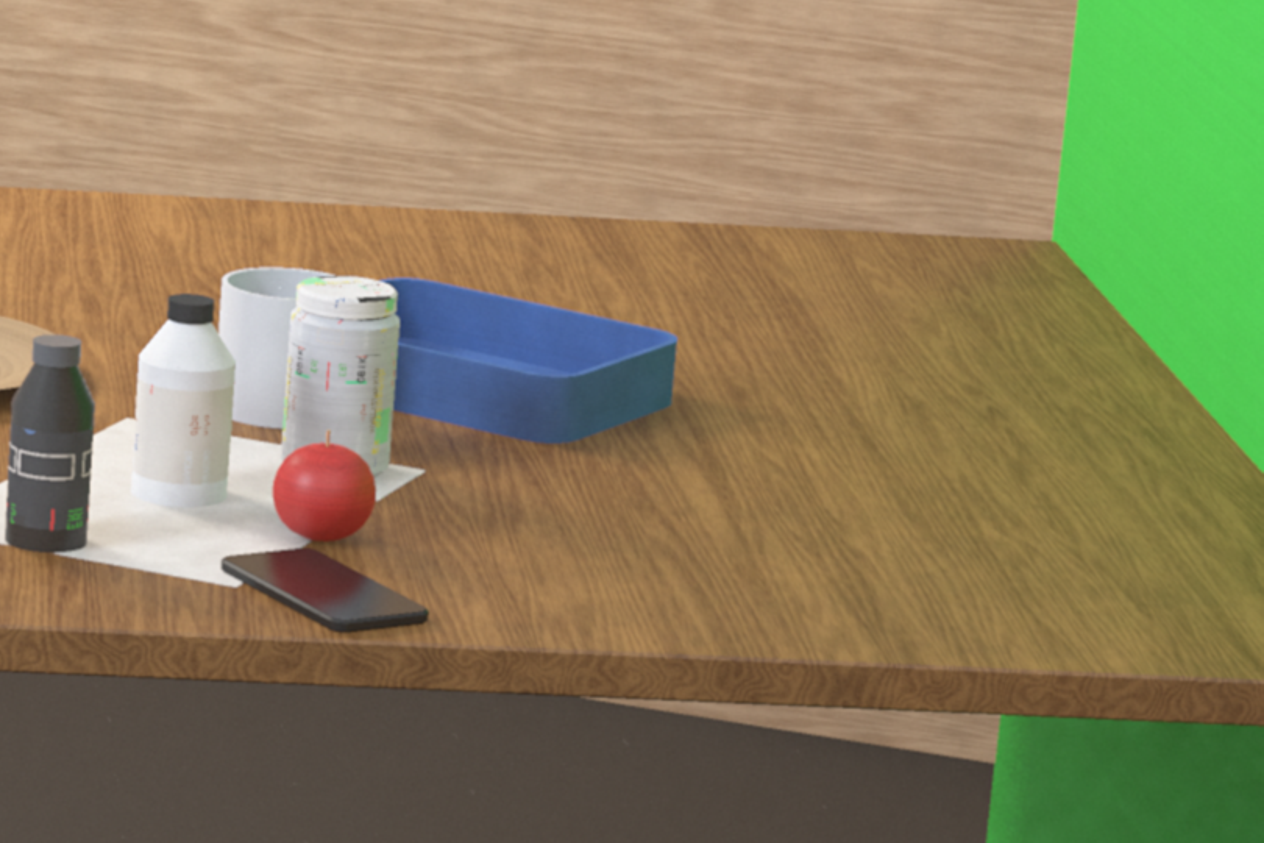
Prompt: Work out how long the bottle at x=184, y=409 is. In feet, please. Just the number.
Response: 0.4

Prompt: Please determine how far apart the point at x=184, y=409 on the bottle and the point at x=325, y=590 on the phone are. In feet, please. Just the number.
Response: 0.7

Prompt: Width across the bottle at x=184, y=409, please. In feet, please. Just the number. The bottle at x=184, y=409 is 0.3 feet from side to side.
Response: 0.3

